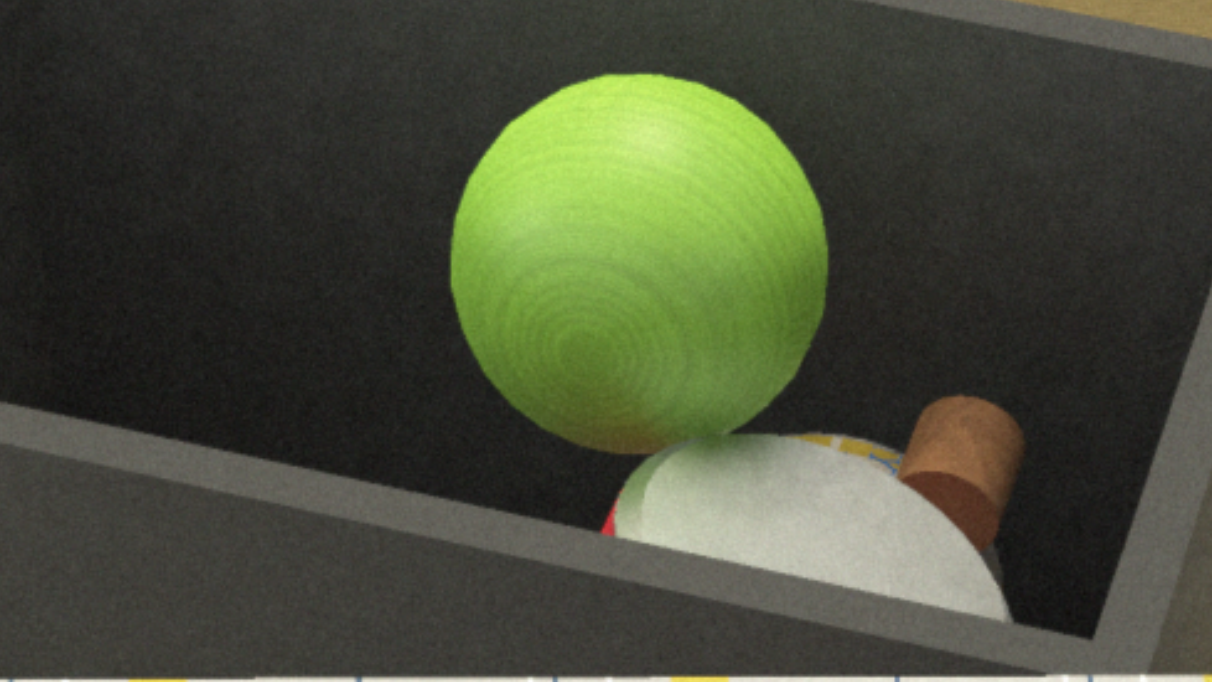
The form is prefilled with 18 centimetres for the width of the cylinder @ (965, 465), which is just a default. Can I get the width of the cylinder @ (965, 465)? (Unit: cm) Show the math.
Depth ≈ 82.8 cm
Opposite edges: (908, 447), (1011, 488)
Apparent size = √((1011 − 908)² + (488 − 447)²) = 111 px
Focal length ≈ 3920 px
Actual size = depth × apparent size / focal length = 82.8 × 111 / 3920 = 2.3 cm
